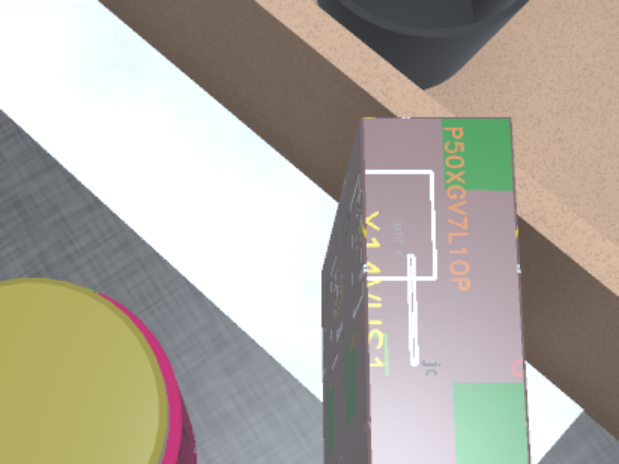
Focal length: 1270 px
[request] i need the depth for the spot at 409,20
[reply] Looks like 51.6 cm.
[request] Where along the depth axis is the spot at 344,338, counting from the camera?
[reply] Maybe 37.4 cm.
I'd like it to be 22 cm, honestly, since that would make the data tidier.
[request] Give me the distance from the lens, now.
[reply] It's 37.4 cm away.
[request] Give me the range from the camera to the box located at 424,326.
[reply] Roughly 31.1 cm.
